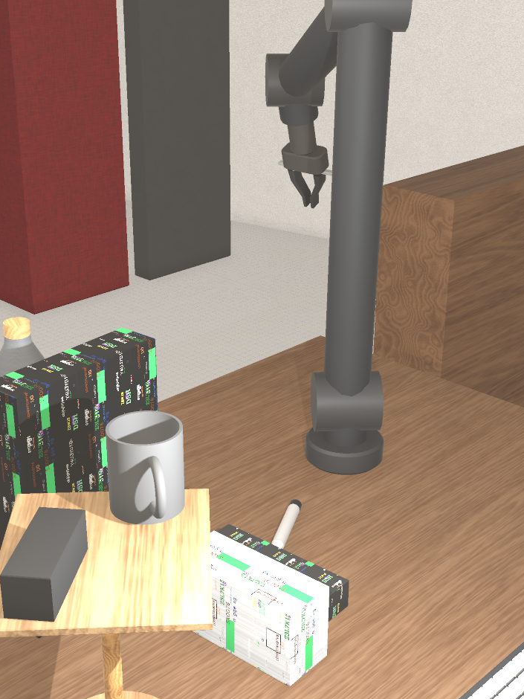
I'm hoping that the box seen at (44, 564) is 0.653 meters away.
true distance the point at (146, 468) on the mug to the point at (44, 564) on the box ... 0.147 meters
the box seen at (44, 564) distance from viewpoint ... 0.863 meters
